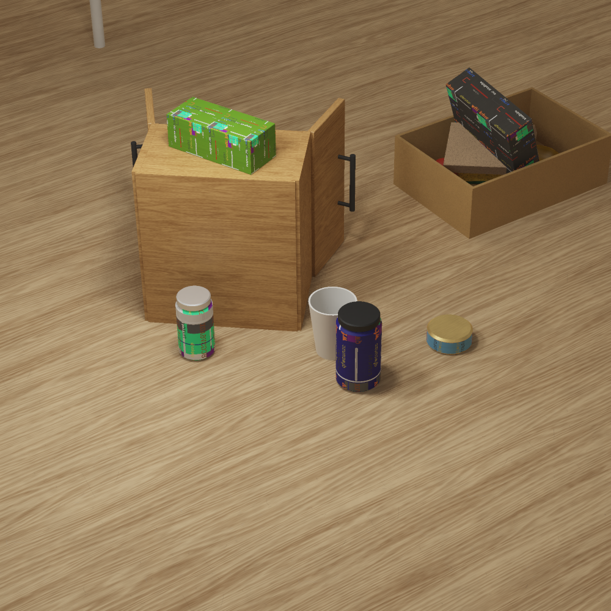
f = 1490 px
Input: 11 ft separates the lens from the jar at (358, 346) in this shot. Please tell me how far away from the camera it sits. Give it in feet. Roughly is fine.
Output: 11 ft
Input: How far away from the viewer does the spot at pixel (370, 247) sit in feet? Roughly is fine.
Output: 13 ft
